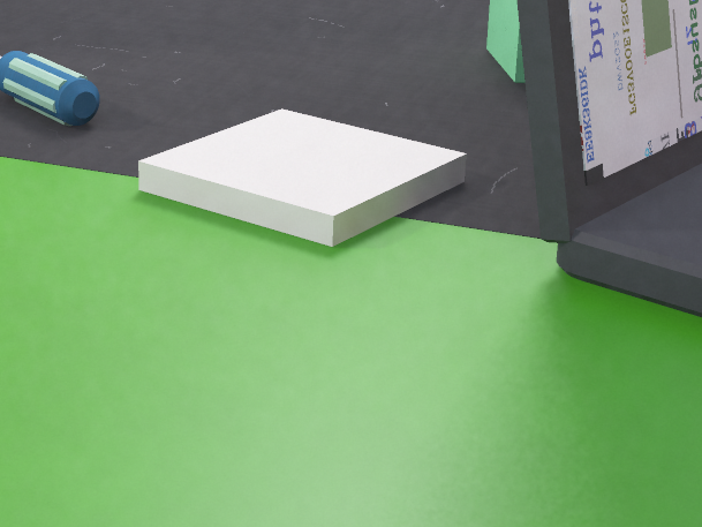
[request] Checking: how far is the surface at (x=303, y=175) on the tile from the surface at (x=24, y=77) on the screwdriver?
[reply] approximately 11.2 centimetres
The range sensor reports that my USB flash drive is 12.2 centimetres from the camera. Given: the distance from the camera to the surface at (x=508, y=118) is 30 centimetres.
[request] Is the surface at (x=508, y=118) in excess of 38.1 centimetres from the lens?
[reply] no
